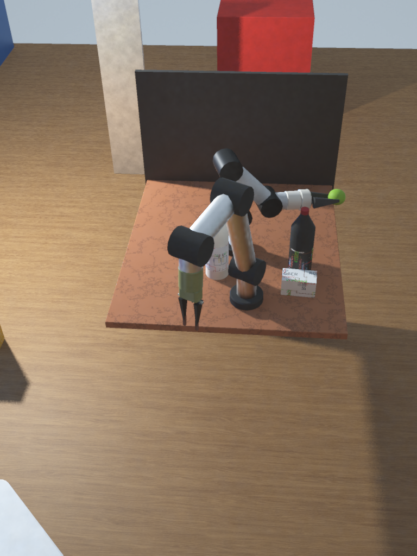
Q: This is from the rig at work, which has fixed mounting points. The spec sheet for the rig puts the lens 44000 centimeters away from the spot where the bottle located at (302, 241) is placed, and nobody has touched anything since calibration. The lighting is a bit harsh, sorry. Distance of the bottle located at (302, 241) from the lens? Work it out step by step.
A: 44000 centimeters can't be right, so I'll go by the picture.
Physical span ≈ 8.5 cm
Opposite edges: (290, 237), (314, 239)
Span in the image = √((314 − 290)² + (239 − 237)²) = 24 px
Focal length ≈ 640 px
Distance from the camera = focal length × physical span / span in the image = 640 × 8.5 / 24 = 226.7 cm
